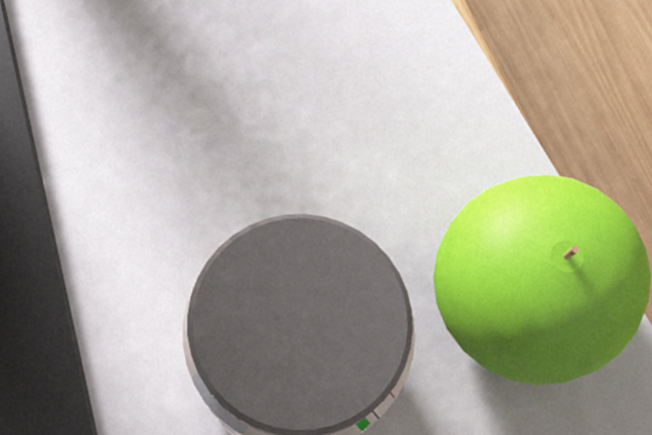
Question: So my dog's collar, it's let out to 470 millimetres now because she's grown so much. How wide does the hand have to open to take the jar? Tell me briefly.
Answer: 77 millimetres or so.

